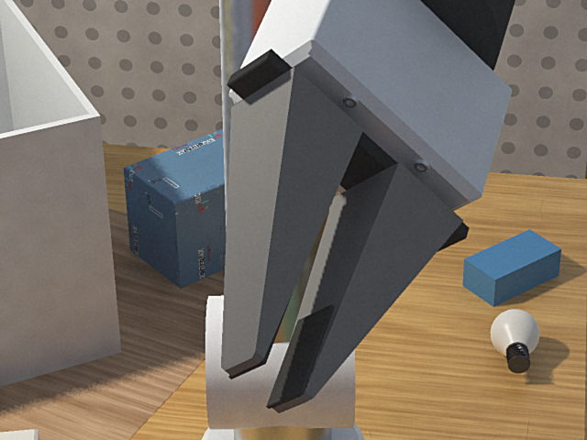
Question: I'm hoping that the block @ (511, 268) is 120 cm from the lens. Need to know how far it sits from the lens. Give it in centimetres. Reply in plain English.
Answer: Close to 102.3 cm.

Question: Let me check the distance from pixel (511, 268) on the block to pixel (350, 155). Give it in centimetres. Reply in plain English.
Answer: roughly 53.8 cm

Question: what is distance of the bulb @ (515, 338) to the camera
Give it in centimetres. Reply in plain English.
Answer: Looks like 95.6 cm.

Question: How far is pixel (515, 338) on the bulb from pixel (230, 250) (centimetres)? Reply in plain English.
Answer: The distance is about 50 cm.

